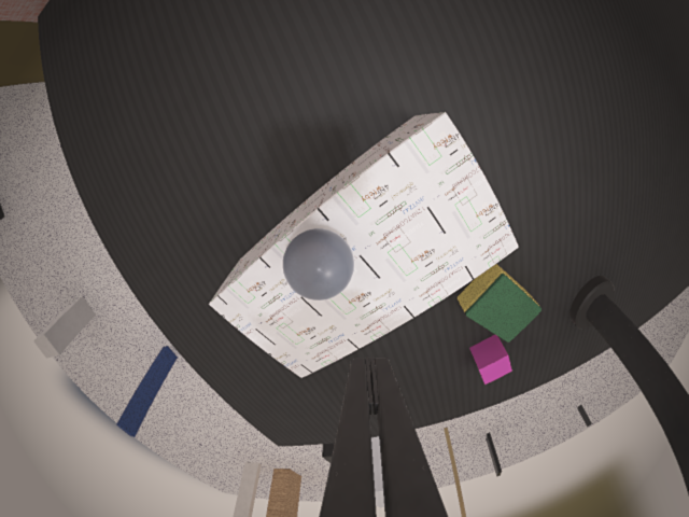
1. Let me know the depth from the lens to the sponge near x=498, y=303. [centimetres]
Roughly 26 centimeters.
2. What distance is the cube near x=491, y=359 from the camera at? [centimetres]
Around 30 centimeters.
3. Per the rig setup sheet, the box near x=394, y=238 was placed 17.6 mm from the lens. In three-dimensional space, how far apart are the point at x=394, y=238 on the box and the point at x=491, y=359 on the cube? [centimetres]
Approximately 24.5 centimeters.
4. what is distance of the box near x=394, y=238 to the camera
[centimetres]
That 17.6 mm doesn't fit this picture. I'd estimate 17.6 centimeters.
